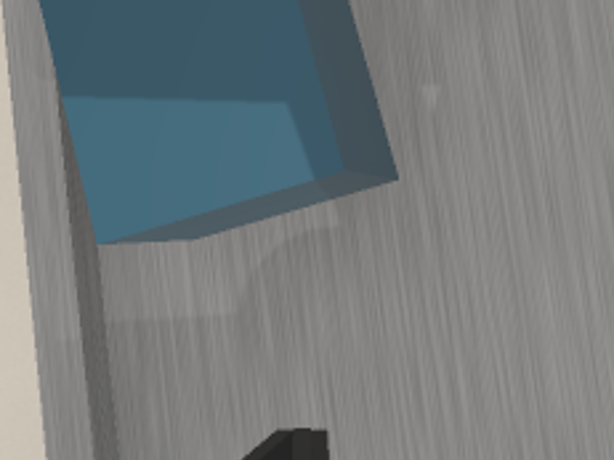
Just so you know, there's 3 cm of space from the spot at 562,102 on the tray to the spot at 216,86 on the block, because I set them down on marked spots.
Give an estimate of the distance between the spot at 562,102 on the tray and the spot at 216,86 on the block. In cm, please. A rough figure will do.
3 cm
